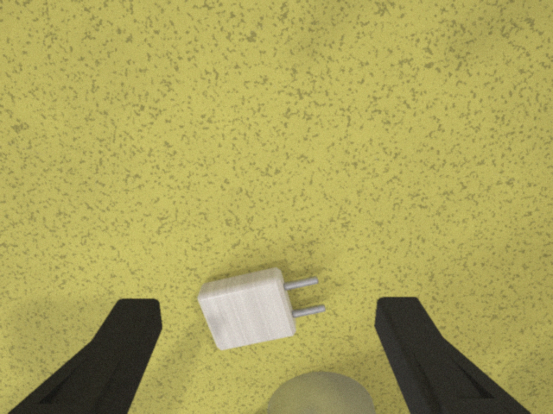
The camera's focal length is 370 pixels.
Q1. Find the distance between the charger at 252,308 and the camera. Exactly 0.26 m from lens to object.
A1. 0.26 m

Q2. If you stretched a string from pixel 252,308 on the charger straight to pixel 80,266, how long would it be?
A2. Approx. 0.129 m

